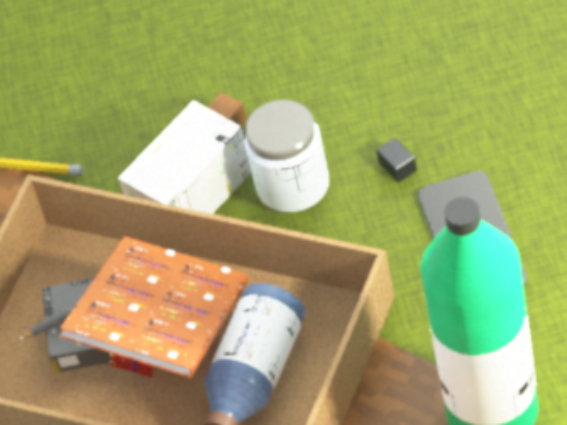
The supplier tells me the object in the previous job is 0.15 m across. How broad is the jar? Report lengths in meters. approx. 0.07 m
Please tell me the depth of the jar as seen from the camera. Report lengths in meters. approx. 2.74 m
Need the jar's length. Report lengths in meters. approx. 0.11 m
